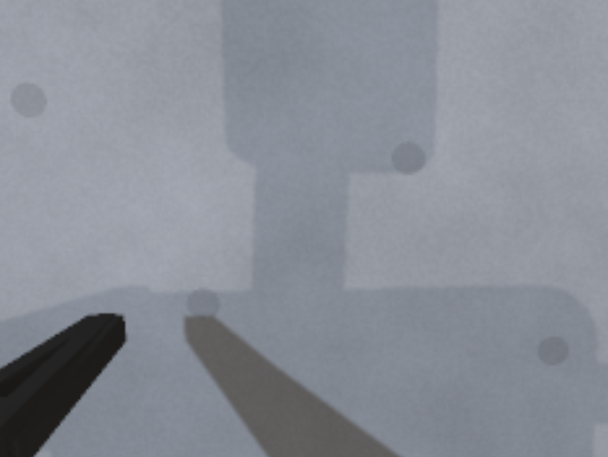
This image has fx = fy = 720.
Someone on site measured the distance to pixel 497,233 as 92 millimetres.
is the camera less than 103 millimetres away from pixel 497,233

Yes

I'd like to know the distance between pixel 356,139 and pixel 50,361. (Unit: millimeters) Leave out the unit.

41

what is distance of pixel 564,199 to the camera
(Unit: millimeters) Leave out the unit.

89

